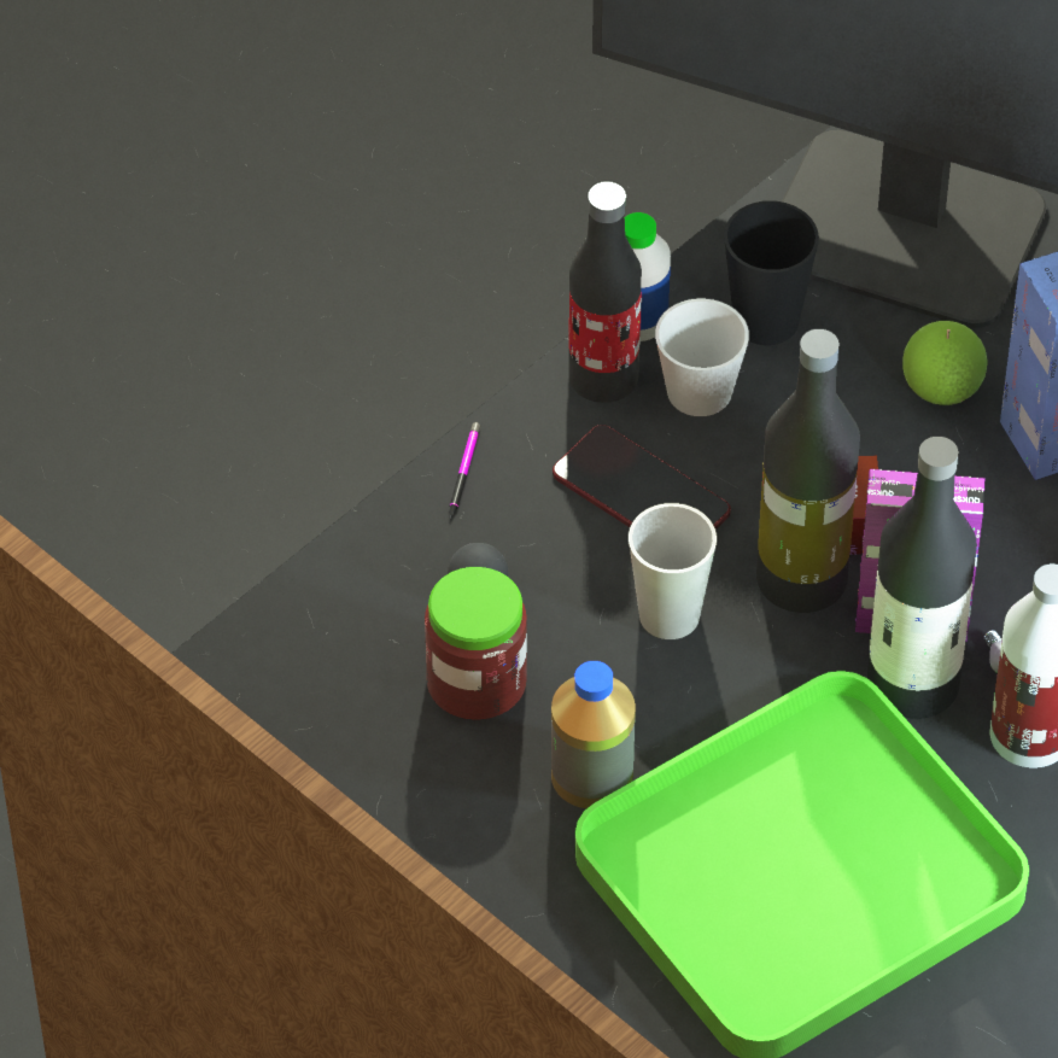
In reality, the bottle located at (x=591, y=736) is 6 cm wide.
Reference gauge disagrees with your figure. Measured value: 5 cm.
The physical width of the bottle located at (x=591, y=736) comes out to 5 cm.
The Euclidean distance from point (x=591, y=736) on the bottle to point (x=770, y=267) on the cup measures 44 cm.
